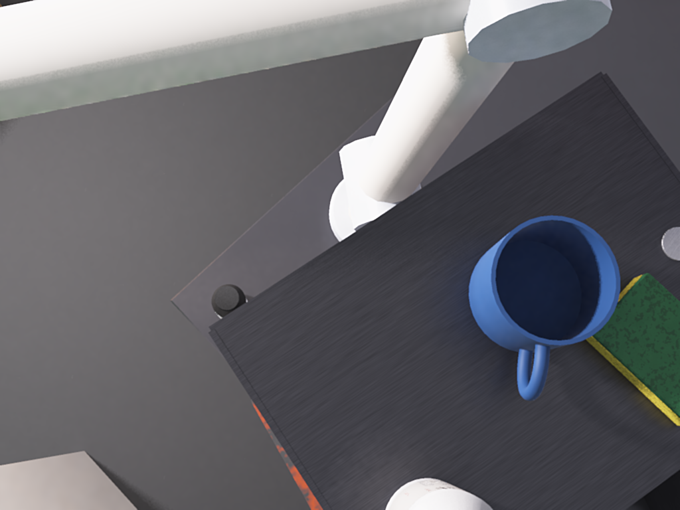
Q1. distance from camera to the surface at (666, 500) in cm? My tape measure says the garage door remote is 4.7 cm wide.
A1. 111.5

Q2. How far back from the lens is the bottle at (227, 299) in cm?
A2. 111.2

